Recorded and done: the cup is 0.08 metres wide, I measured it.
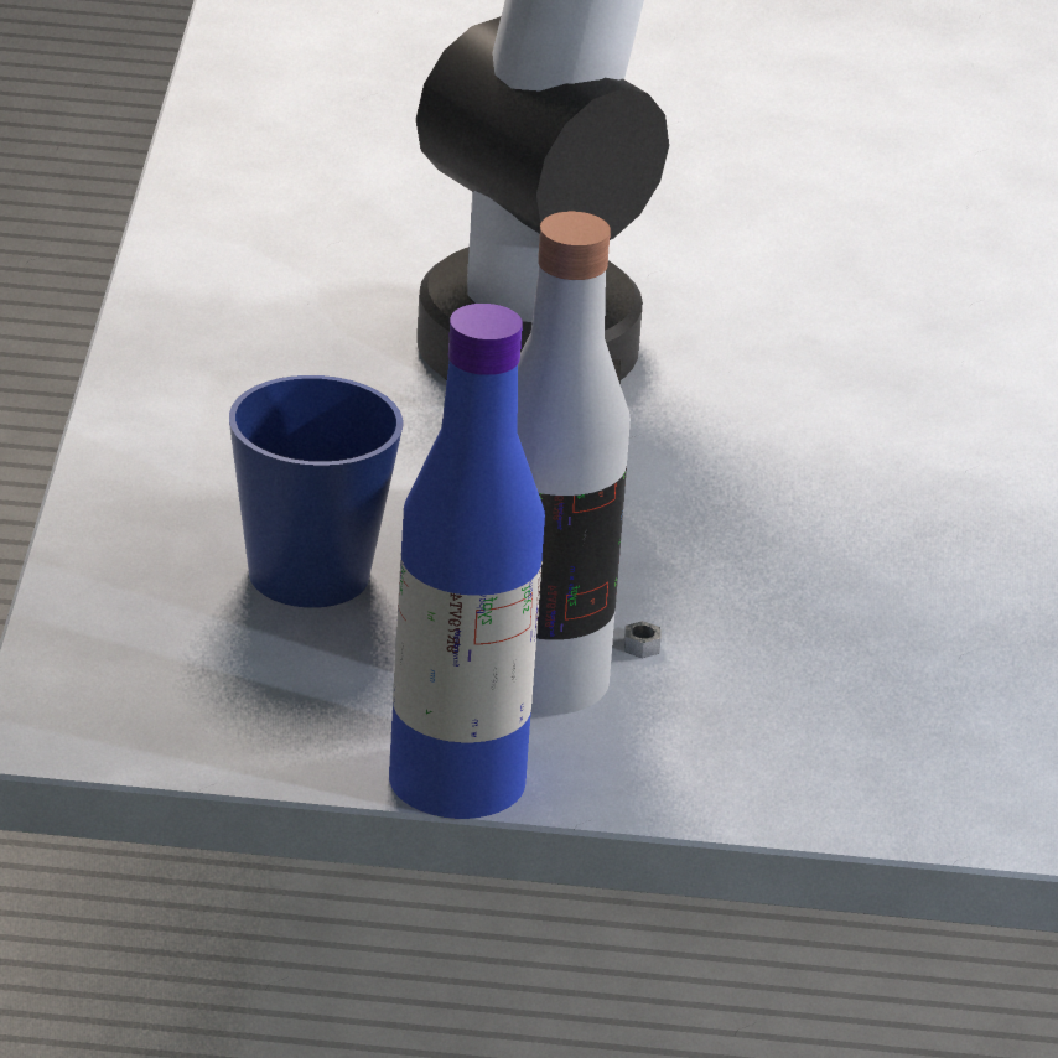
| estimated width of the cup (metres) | 0.08 |
